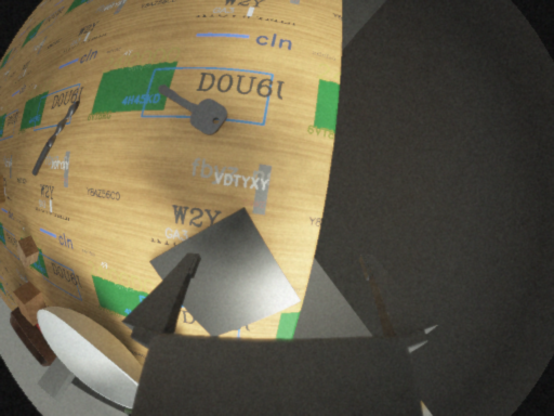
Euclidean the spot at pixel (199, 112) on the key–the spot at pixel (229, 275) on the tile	4 in
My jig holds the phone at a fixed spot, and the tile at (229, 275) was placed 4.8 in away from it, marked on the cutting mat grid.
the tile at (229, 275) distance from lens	4.8 in
